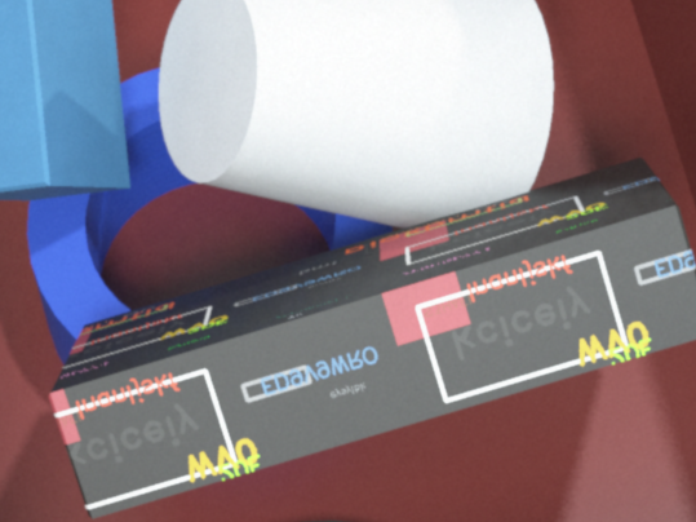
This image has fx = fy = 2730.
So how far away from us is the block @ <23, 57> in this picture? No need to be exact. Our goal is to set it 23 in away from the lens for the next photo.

Roughly 30 in.

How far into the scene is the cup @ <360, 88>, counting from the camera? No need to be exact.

30 in from the camera.

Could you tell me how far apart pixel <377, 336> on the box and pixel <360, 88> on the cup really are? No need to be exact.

The distance is about 3 in.

